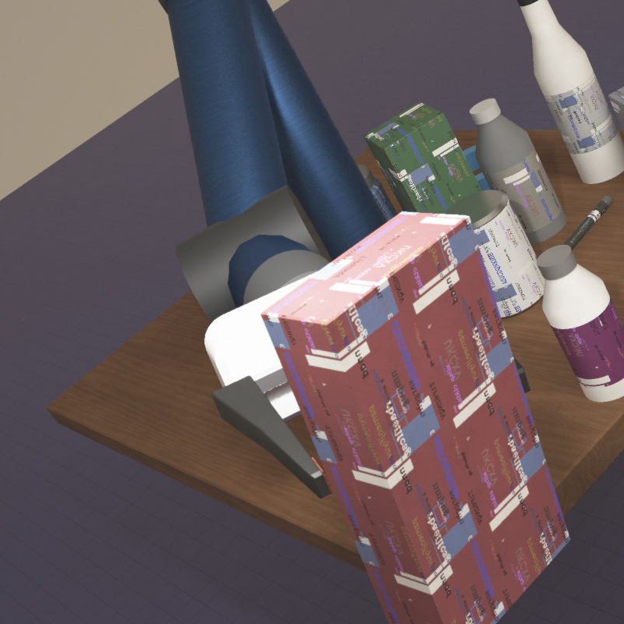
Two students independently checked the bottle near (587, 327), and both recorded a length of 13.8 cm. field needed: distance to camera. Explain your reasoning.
Physical size ≈ 13.8 cm, as given
Opposite edges: (549, 249), (622, 395)
Size in pixels = √((622 − 549)² + (395 − 249)²) = 163 px
Focal length ≈ 1200 px
Distance from the camera = focal length × physical size ÷ size in pixels = 1200 × 13.8 ÷ 163 = 101.6 cm
